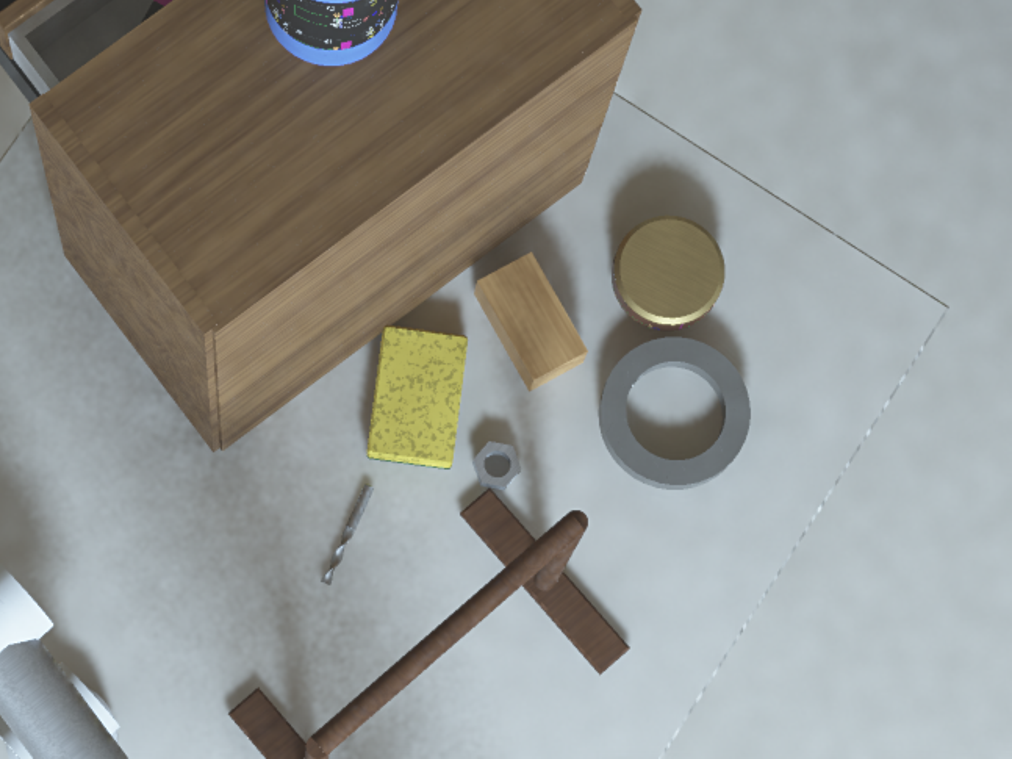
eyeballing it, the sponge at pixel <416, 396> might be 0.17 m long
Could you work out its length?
0.1 m.
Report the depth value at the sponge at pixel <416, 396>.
3.04 m.
